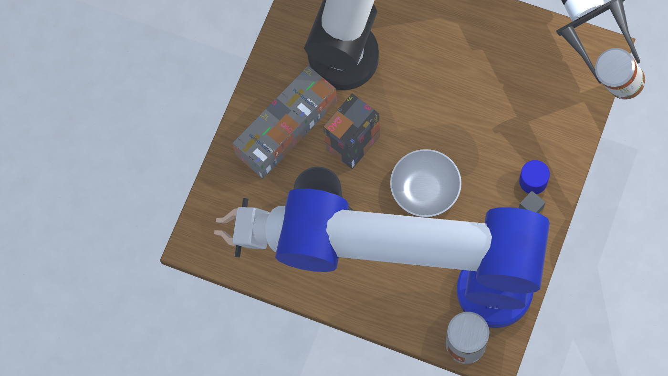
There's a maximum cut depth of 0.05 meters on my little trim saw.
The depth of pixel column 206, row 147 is 3.72 meters.
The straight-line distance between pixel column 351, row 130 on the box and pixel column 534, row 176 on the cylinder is 0.35 meters.
